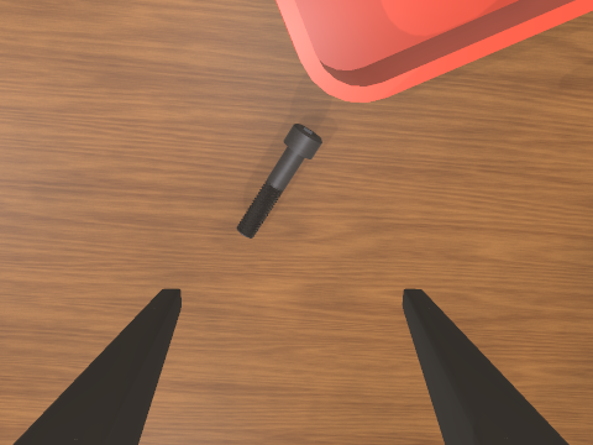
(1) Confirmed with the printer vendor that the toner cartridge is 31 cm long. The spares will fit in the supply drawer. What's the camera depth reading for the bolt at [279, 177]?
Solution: ~25.6 cm.
